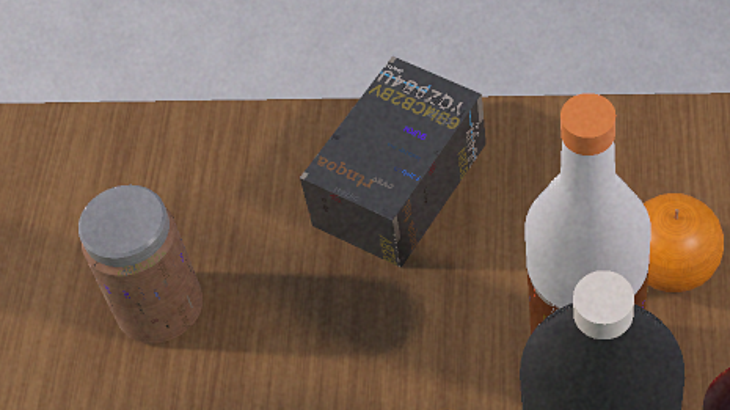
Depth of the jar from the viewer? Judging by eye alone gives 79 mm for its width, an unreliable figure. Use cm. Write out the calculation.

Physical size ≈ 5.9 cm
Endpoints: (100, 284), (183, 242)
Size in pixels = √((183 - 100)² + (284 - 242)²) = 93 px
Focal length ≈ 1560 px
Distance = focal length × physical size / size in pixels = 1560 × 5.9 / 93 = 99.0 cm
